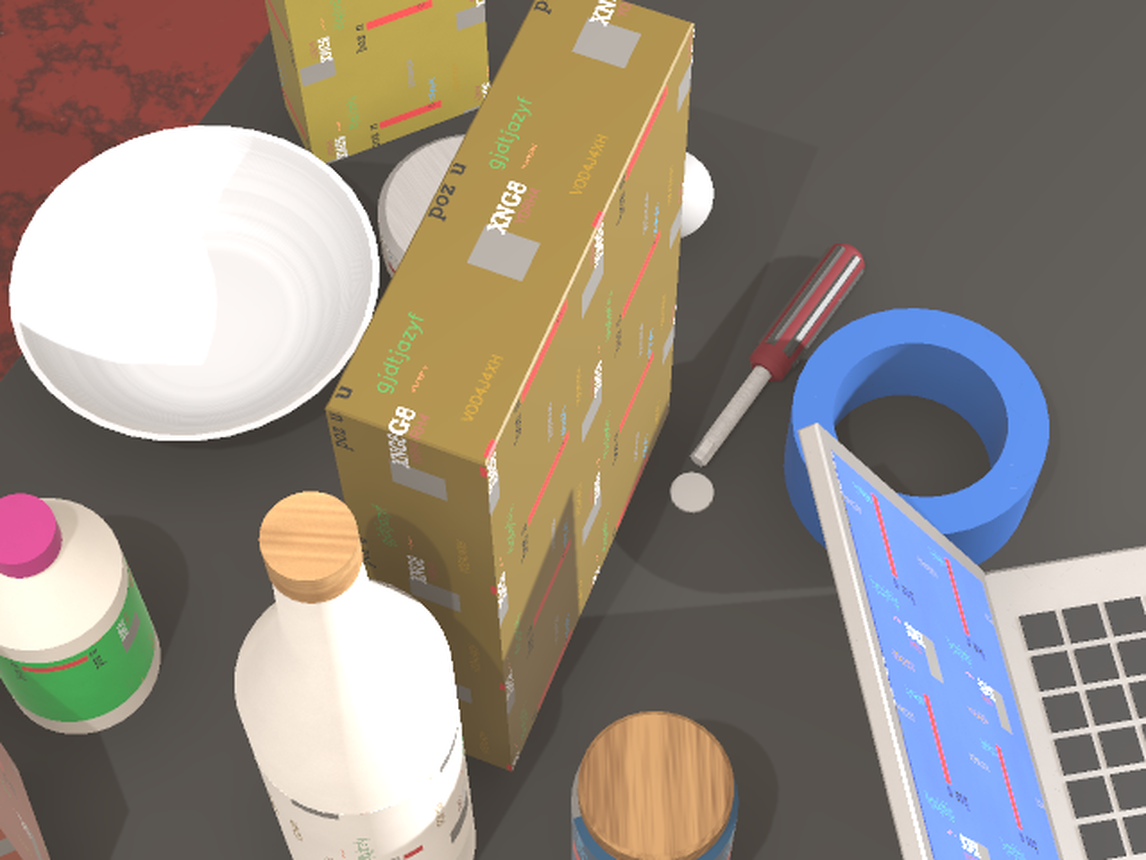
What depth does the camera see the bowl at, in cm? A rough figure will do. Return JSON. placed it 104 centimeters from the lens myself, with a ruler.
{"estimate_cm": 104}
